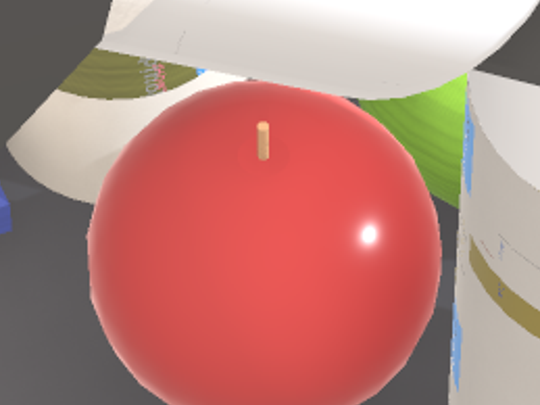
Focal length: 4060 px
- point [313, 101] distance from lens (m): 0.891
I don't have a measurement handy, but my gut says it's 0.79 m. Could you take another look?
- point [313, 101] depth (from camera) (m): 0.891
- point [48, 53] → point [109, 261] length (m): 0.458
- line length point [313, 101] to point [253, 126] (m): 0.017
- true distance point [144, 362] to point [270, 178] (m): 0.05
